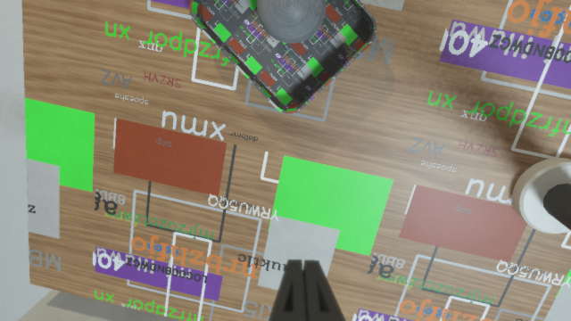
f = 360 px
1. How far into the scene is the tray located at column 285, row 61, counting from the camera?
Relative to the camera, the tray located at column 285, row 61 sits at a depth of 421 mm.
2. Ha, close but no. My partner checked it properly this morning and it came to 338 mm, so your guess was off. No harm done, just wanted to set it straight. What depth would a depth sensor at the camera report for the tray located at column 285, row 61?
The tray located at column 285, row 61 sits 338 mm from the camera.
